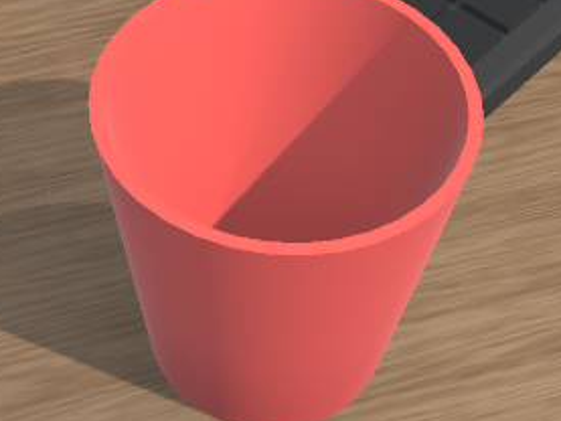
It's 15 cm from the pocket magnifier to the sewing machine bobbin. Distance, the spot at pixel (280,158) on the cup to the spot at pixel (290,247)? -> 8.8 cm
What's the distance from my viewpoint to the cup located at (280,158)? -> 38.3 cm
